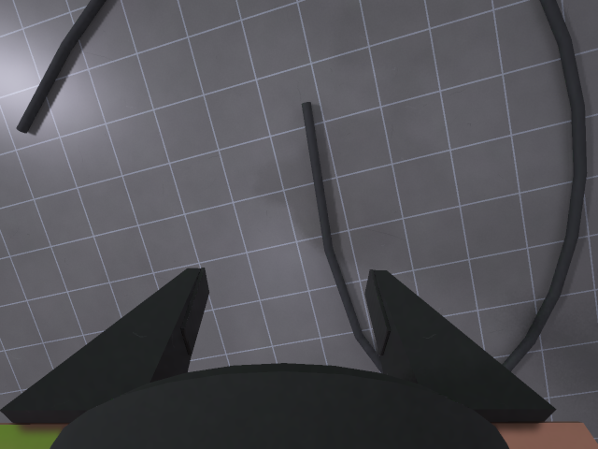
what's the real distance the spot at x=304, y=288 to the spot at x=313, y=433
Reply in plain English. 19.4 cm
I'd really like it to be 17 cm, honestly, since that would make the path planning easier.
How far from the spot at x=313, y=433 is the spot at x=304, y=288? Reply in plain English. Looks like 19.4 cm.
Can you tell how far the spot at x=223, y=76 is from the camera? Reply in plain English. 20.7 cm or so.
